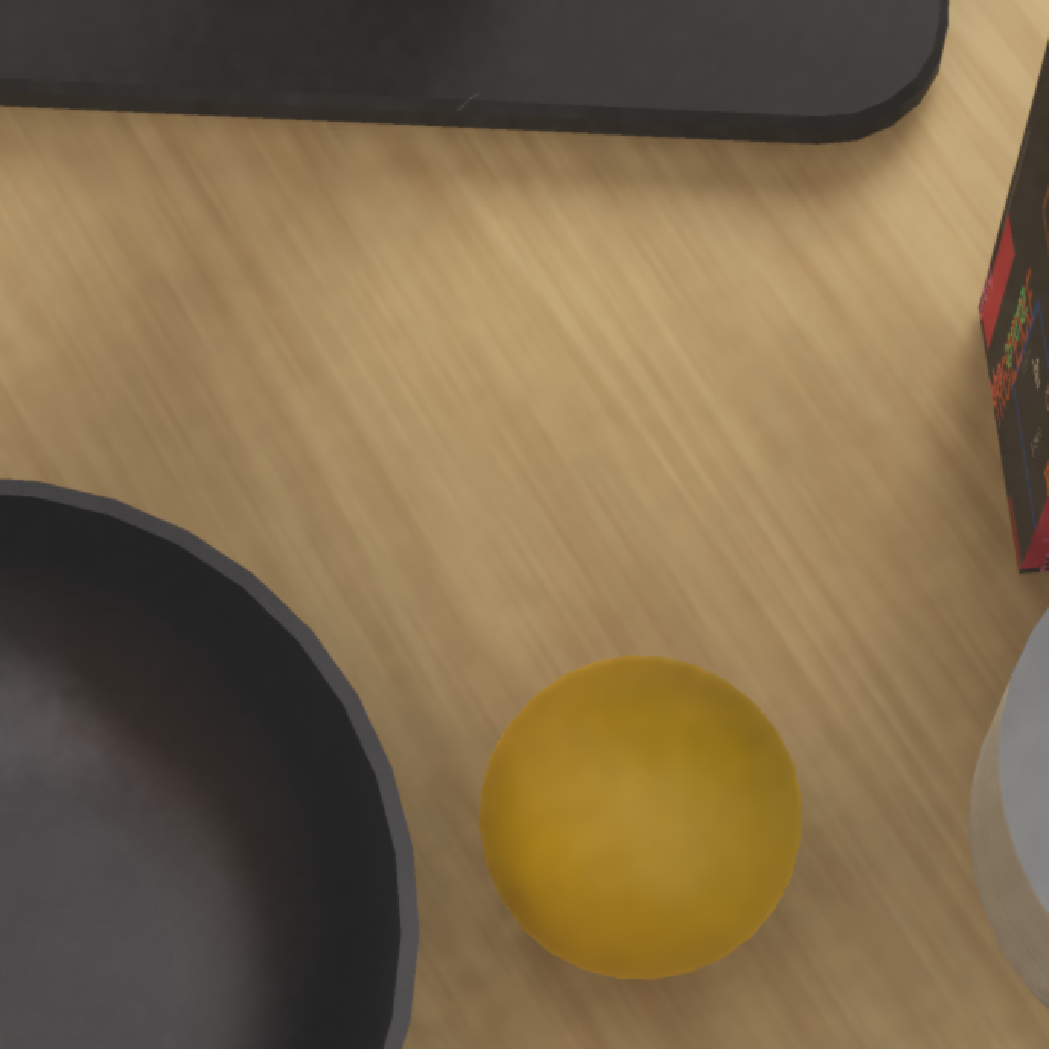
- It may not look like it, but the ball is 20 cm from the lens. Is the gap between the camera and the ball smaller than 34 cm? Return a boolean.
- true
